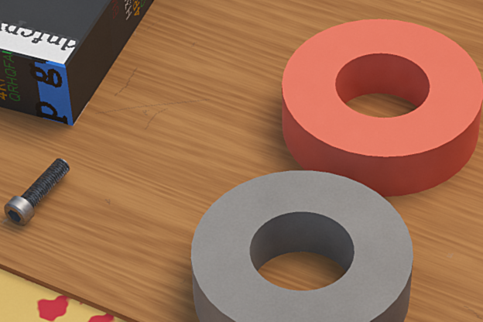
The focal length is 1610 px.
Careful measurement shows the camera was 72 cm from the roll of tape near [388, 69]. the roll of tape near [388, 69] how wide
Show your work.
Distance from the camera = 72.0 cm (given)
Endpoints: (282, 107), (481, 107)
Span in the image = 481 - 282 = 199 px
True span = distance from the camera · span in the image / focal length = 72.0 · 199 / 1610 = 8.9 cm
